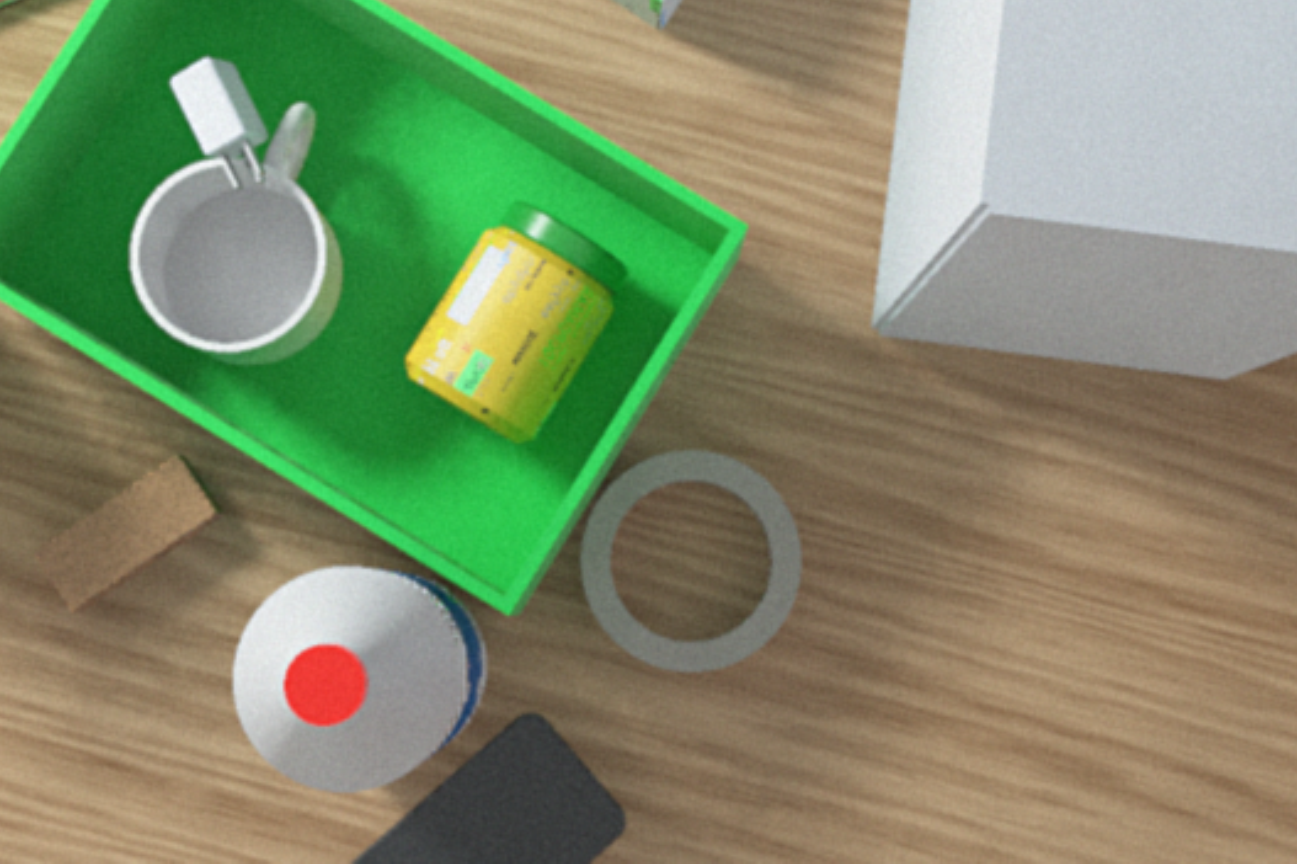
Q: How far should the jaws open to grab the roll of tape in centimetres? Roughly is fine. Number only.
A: 10
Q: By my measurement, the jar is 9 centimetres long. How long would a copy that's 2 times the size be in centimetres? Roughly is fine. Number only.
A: 18
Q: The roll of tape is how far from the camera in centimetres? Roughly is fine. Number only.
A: 126
